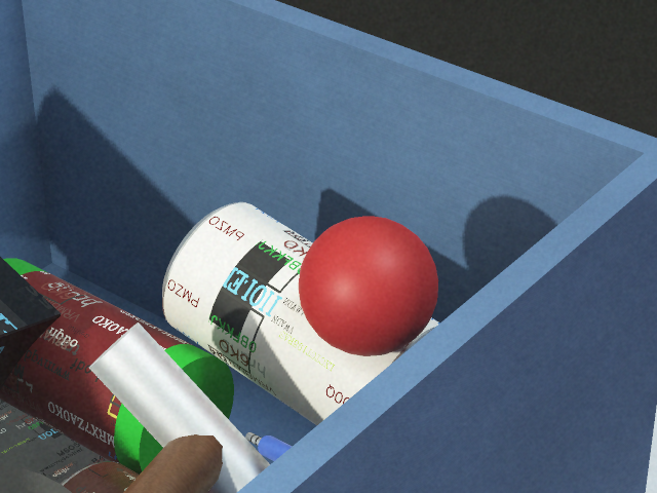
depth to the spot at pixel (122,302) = 100.8 cm
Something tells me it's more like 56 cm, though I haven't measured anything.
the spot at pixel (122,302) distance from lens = 100.8 cm
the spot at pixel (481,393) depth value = 65 cm
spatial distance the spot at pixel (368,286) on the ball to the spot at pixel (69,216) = 35.9 cm
